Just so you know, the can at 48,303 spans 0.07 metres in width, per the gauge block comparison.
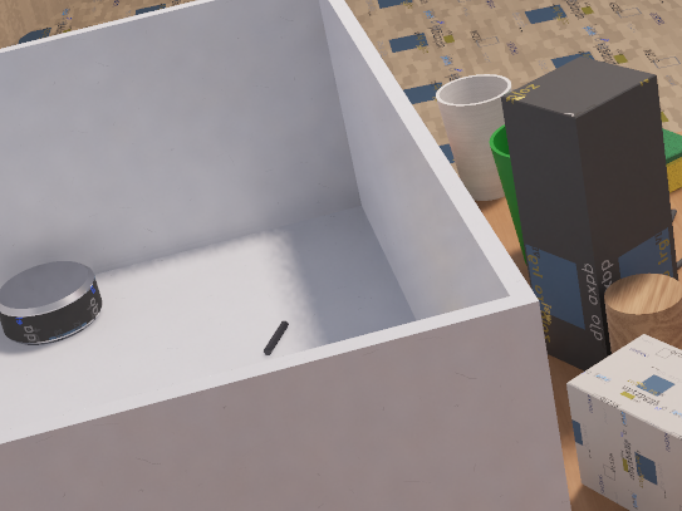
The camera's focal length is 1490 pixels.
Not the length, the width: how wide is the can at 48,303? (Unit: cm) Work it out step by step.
Real size = 7.0 cm, as given
So the width is 7.0 cm.
